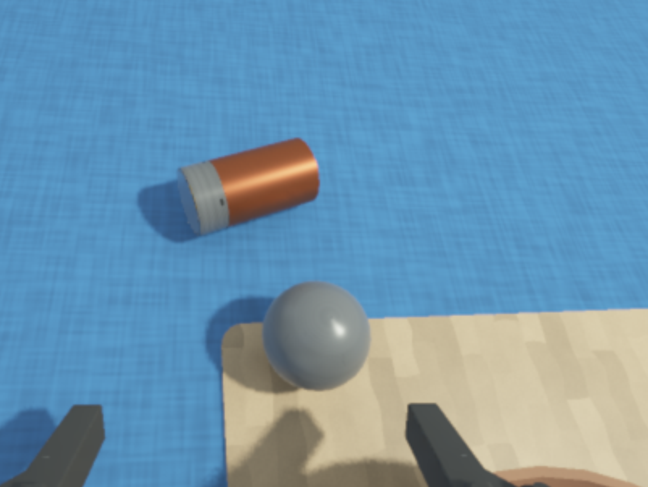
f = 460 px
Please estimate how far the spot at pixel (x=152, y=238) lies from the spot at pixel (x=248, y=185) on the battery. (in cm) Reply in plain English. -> I'd say 5.4 cm.
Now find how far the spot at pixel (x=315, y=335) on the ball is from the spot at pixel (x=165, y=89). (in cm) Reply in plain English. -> The distance is about 17.7 cm.
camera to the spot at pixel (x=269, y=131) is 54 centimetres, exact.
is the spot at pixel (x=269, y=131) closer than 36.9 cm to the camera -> No.
